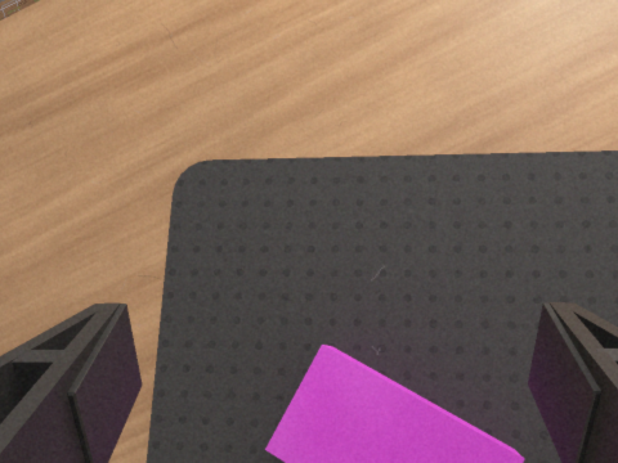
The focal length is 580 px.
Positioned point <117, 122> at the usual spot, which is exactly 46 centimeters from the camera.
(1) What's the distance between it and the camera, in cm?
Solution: 46 centimeters
